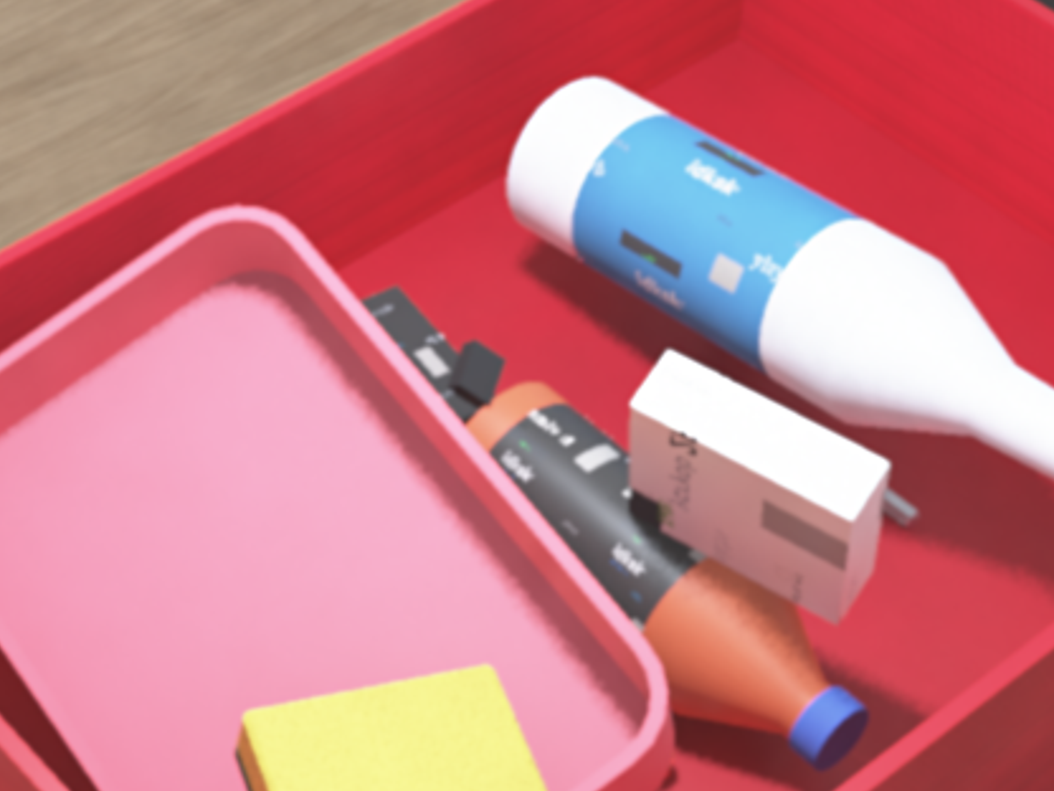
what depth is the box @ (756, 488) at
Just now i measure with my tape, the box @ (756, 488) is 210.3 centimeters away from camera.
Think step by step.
Distance = 210.3 cm (your figure)
Answer: 210.3 cm
